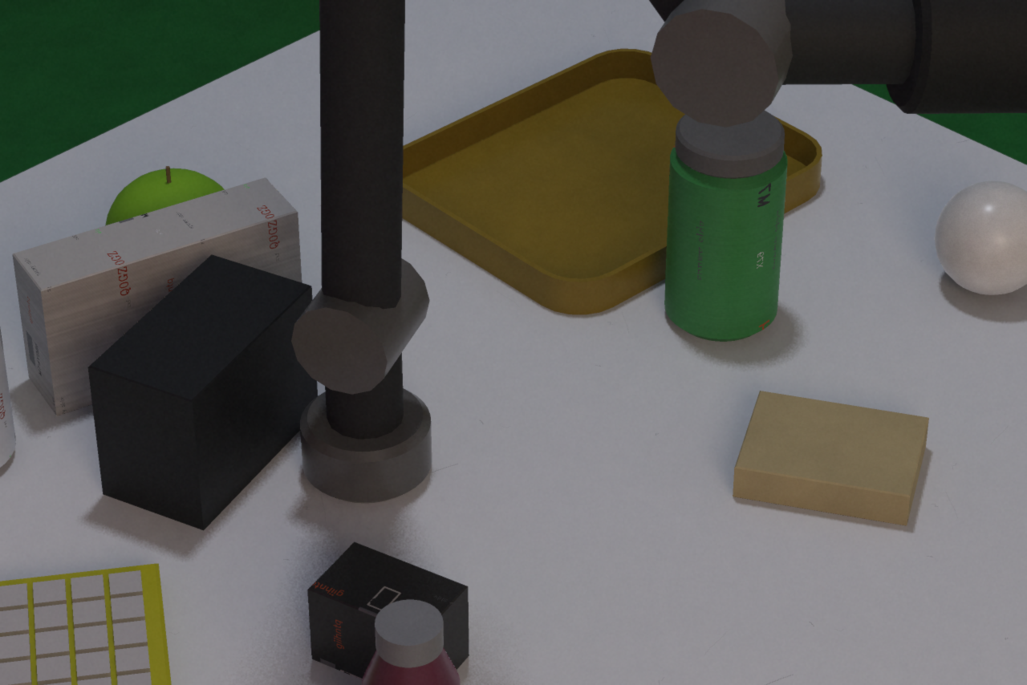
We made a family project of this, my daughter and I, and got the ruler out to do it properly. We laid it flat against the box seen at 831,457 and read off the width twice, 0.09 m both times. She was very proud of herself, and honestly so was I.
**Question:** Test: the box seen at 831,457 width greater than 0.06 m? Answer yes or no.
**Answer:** Yes.

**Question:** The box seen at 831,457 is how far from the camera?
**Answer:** 1.38 m from the camera.

